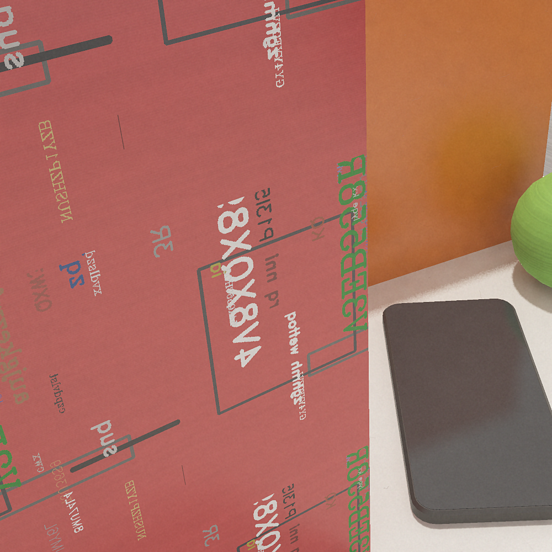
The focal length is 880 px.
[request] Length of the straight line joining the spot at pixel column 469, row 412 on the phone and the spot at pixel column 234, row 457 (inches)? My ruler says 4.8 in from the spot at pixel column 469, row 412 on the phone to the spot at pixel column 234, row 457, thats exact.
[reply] 4.8 in
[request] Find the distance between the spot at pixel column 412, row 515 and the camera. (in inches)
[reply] Approximately 11 in
